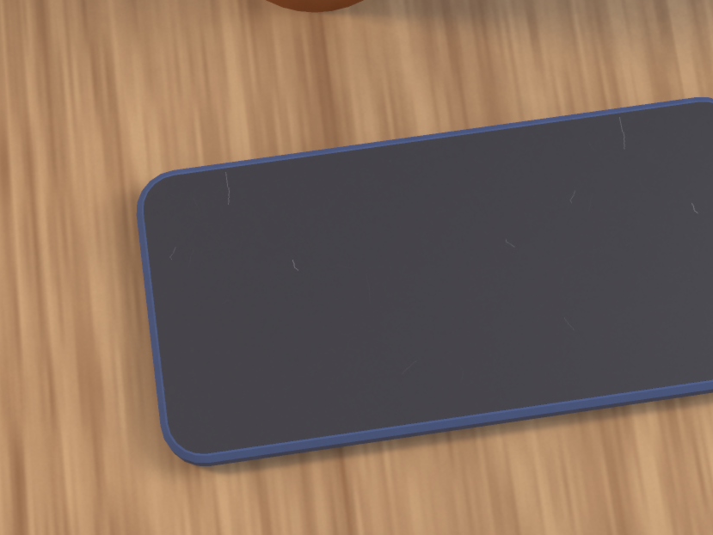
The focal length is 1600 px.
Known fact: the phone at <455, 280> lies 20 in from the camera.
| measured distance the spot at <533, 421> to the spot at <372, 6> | 6 in |
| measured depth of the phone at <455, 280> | 20 in |
